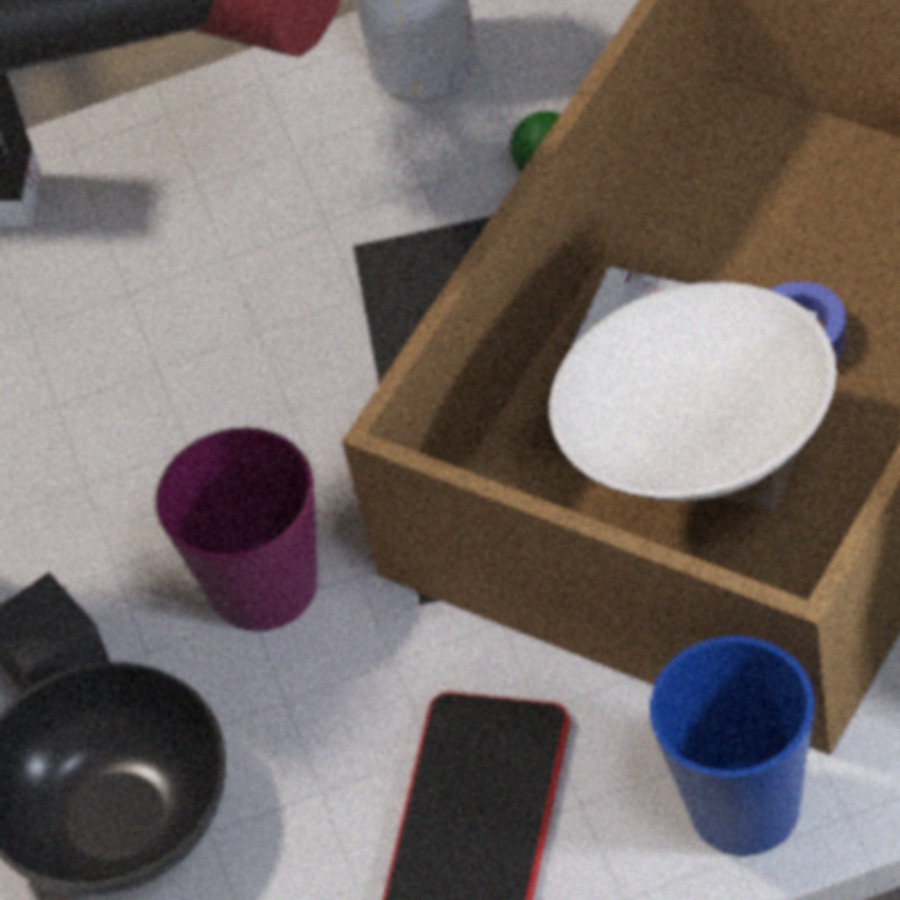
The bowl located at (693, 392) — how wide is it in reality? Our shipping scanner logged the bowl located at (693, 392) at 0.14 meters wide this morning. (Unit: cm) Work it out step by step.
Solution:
True size = 14.0 cm (your figure)
No estimate is needed, so the answer is 14.0 cm.
